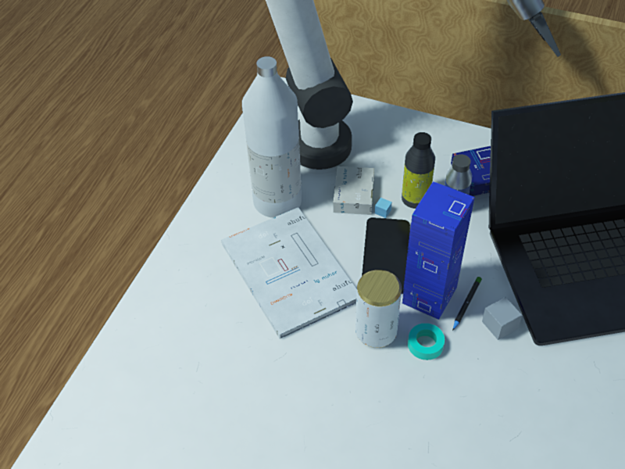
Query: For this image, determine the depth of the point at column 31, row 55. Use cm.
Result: 325.1 centimeters
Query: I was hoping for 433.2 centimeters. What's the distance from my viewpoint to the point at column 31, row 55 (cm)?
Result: 325.1 centimeters
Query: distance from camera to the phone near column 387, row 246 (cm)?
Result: 140.7 centimeters
